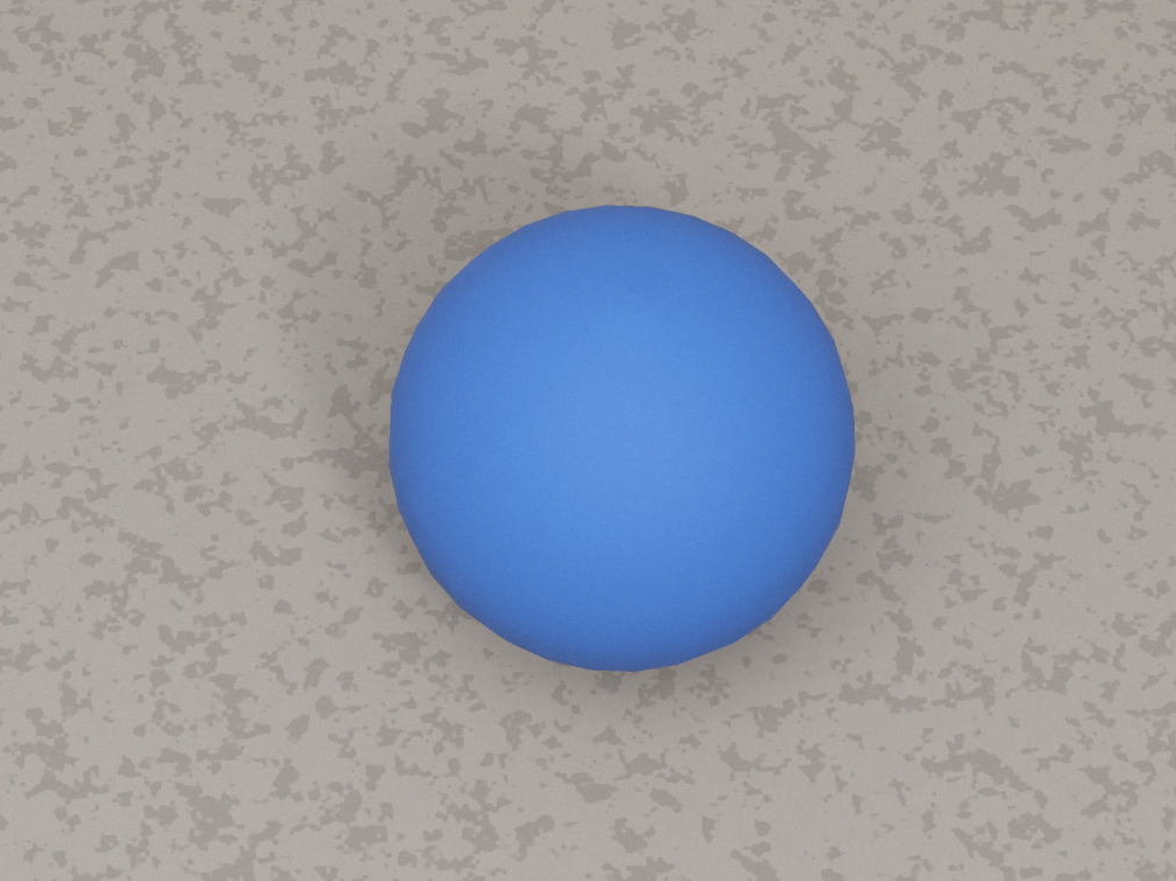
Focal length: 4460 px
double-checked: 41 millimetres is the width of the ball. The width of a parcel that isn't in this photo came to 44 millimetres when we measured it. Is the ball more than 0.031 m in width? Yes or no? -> yes
